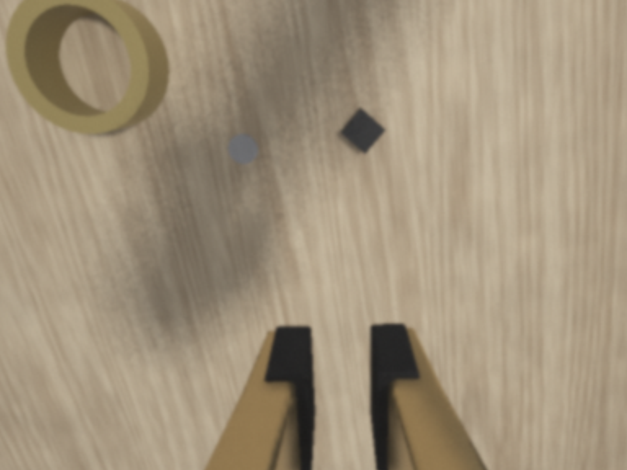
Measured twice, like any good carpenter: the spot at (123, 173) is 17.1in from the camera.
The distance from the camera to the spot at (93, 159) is 17in.
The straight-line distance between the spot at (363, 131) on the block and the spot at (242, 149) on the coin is 4.2in.
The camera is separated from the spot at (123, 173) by 17.1in.
